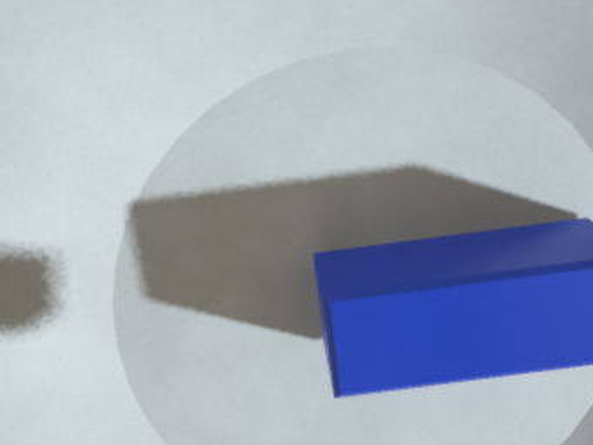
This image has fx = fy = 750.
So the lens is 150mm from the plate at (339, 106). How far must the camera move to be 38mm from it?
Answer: 112mm
